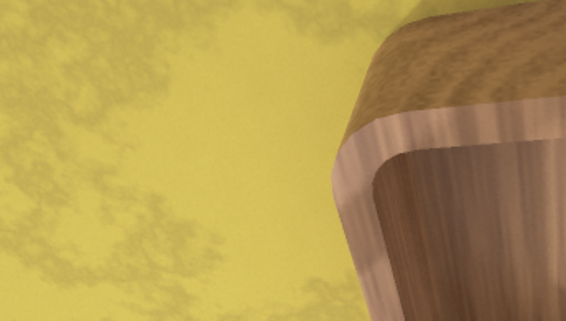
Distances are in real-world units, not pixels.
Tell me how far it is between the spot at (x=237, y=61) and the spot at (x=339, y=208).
roughly 4.9 centimetres
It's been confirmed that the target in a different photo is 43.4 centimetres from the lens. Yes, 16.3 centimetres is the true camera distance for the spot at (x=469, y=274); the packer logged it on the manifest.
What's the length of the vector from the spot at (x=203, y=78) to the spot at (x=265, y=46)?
roughly 1.9 centimetres
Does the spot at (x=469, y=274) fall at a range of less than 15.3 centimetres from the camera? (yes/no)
no
